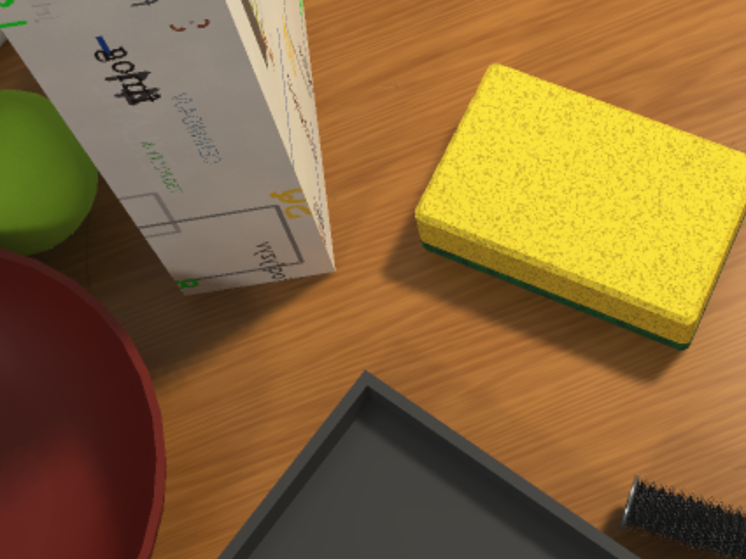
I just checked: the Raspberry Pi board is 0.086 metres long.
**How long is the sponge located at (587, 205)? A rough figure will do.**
0.11 metres

